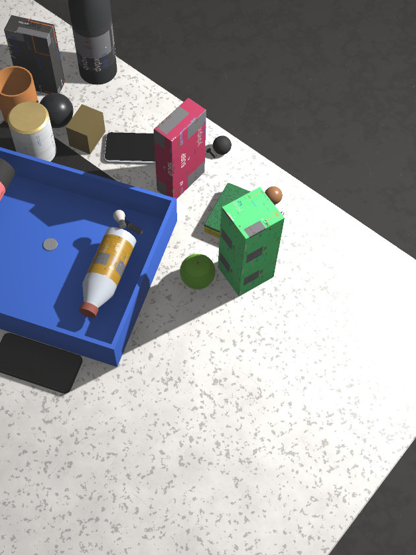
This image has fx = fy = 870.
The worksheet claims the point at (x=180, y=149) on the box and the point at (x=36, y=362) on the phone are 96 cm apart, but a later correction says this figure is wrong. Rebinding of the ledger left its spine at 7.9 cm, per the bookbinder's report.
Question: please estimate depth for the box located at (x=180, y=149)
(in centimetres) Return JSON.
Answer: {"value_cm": 148}

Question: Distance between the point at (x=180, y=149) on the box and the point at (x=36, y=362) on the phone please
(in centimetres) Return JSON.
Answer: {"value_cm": 43}

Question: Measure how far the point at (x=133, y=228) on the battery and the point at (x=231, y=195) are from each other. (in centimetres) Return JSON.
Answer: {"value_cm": 19}

